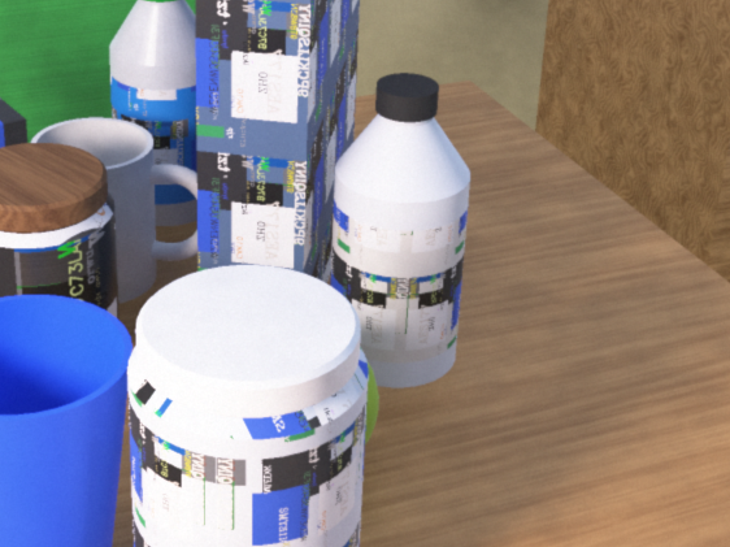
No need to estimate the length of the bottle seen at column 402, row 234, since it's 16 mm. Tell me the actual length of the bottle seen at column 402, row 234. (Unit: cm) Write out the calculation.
16 mm can't be right, so I'll go by the picture.
Depth ≈ 70.6 cm
Opposite edges: (387, 386), (409, 73)
Size in pixels = √((409 - 387)² + (386 - 73)²) = 314 px
Focal length ≈ 1430 px
Physical size = depth · size in pixels / focal length = 70.6 · 314 / 1430 = 15.5 cm
